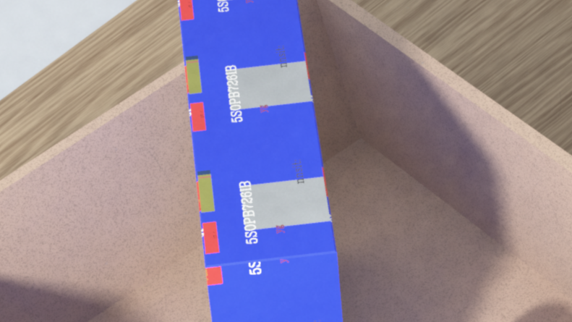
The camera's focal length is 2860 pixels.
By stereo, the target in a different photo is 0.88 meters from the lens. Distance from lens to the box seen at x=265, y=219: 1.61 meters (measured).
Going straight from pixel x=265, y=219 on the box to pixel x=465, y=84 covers 0.24 meters.
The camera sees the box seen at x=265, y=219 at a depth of 1.61 meters.
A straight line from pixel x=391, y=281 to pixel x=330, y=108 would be 0.15 meters long.
